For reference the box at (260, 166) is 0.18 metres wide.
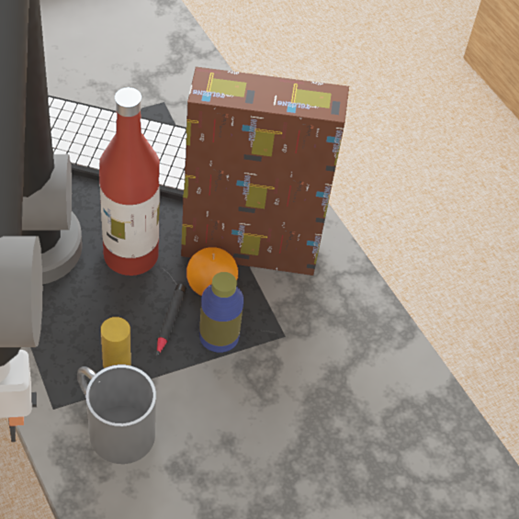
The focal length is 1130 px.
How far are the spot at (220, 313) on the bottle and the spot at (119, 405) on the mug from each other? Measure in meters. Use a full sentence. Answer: Between the spot at (220, 313) on the bottle and the spot at (119, 405) on the mug, the distance is 0.17 metres.
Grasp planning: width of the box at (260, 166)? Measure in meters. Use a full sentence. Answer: The width of the box at (260, 166) is 0.18 metres.
